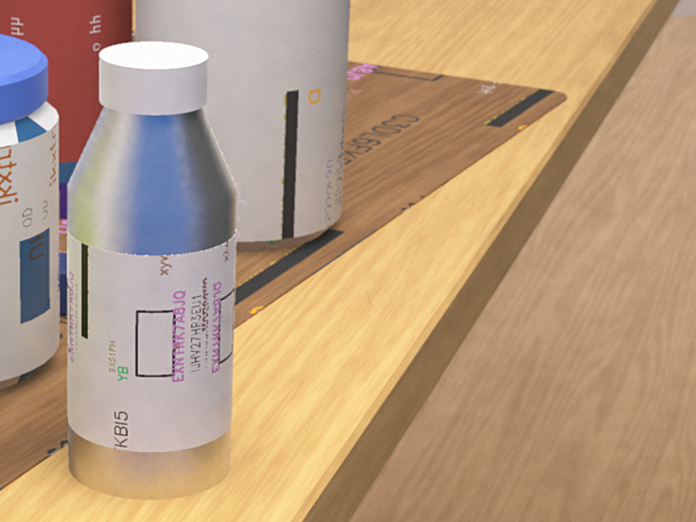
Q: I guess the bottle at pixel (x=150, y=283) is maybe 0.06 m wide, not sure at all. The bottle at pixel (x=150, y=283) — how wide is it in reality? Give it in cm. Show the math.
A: Distance from the camera ≈ 62.2 cm
Edge pixels: (67, 270), (234, 270)
Span in the image = 234 − 67 = 167 px
Focal length ≈ 2210 px
Actual span = distance from the camera × span in the image ÷ focal length = 62.2 × 167 ÷ 2210 = 4.7 cm
